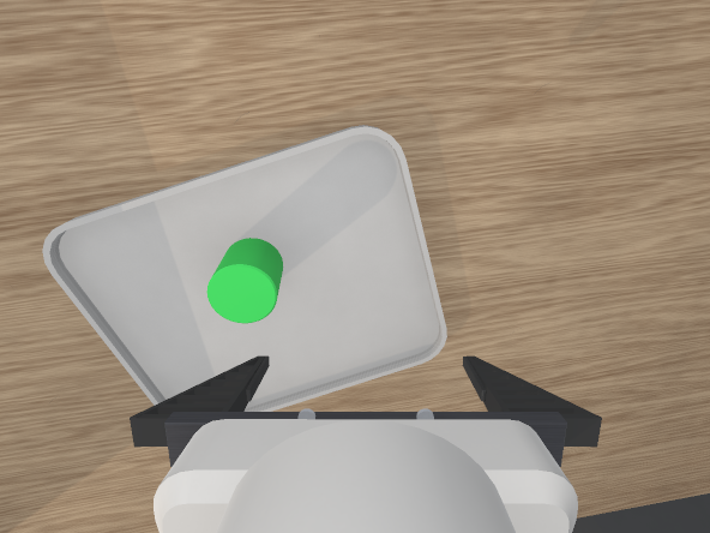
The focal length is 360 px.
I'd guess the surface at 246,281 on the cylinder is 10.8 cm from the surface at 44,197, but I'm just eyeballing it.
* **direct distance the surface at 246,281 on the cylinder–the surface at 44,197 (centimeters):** 12.4
